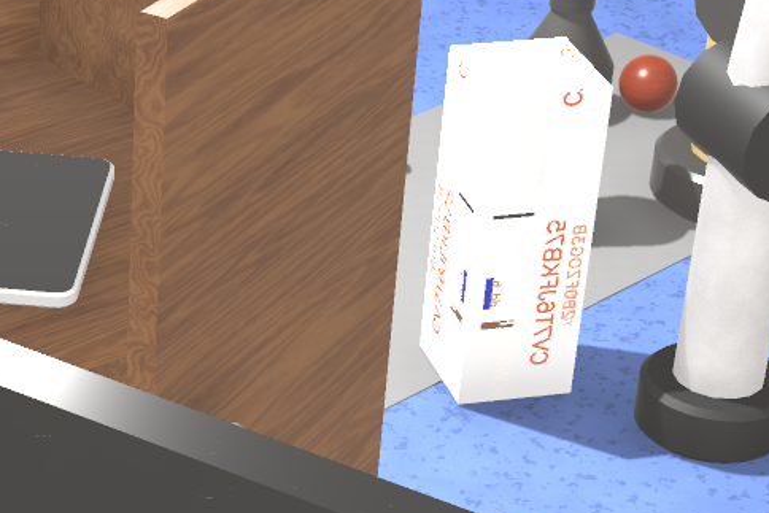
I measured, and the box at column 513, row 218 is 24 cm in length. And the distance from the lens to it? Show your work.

Real size = 24.0 cm (your figure)
Endpoints: (497, 400), (534, 39)
Size in pixels = √((534 − 497)² + (400 − 39)²) = 363 px
Focal length ≈ 2520 px
Distance from the camera = focal length × real size ÷ size in pixels = 2520 × 24.0 ÷ 363 = 166.6 cm
